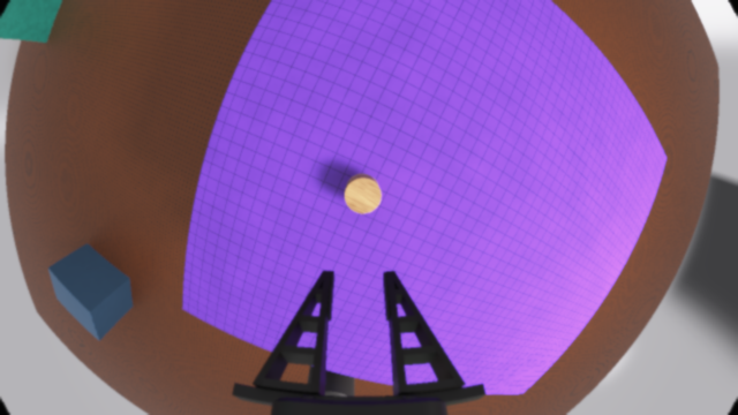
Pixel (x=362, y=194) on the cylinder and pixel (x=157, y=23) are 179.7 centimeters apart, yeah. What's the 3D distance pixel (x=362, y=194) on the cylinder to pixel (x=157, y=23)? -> 179.7 centimeters.
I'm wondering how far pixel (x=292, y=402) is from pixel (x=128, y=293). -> About 241 centimeters.
